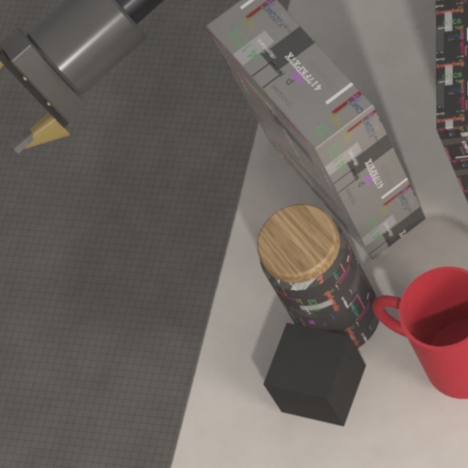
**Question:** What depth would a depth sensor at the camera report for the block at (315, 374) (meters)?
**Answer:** about 2.15 m

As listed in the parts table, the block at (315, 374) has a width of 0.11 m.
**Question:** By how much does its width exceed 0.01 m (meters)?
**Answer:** 0.1 m

